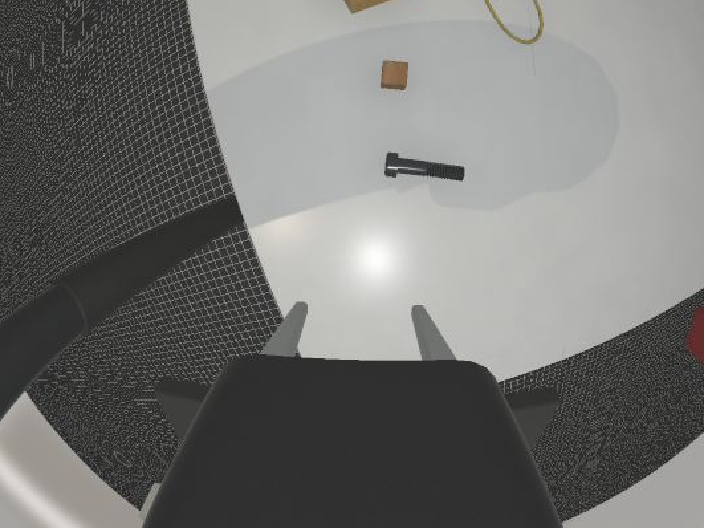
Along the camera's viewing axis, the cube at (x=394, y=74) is 18 centimeters out.
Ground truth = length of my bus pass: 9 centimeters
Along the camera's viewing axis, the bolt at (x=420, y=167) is 20 centimeters out.
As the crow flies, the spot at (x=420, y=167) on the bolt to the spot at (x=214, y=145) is 91 centimeters.
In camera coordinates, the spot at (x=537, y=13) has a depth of 16 centimeters.
